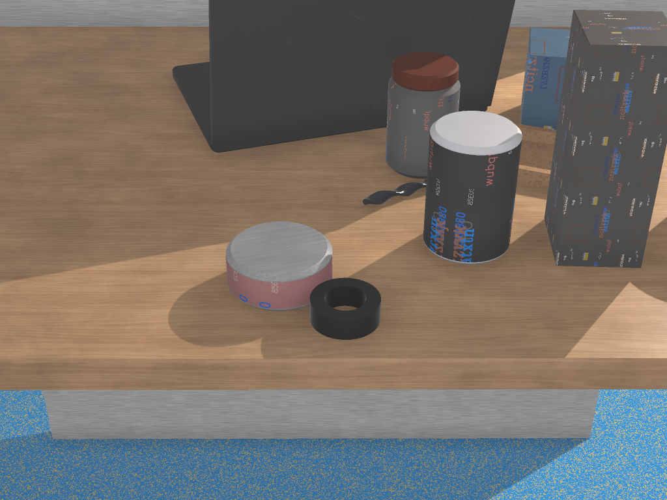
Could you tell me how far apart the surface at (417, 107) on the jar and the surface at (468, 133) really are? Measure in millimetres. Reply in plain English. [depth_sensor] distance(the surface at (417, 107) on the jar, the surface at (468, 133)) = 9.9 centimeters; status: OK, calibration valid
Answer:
A straight line from the surface at (417, 107) on the jar to the surface at (468, 133) would be 99 mm long.
